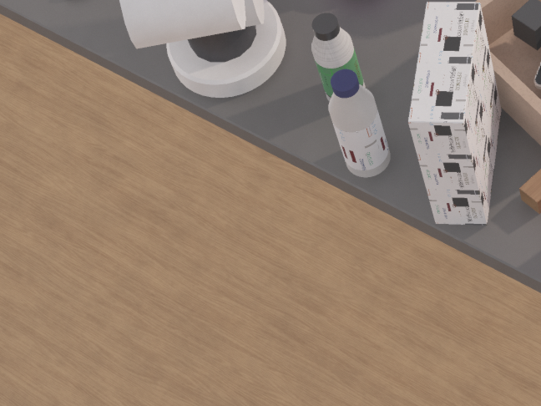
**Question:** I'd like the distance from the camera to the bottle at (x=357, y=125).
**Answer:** 2.19 meters

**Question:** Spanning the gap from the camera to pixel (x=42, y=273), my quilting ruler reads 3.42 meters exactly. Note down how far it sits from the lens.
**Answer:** 3.42 meters

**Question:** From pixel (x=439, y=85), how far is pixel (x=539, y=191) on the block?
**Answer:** 0.2 meters

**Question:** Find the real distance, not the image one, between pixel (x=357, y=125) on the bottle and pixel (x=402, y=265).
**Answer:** 1.11 meters

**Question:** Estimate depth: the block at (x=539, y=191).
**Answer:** 2.19 meters

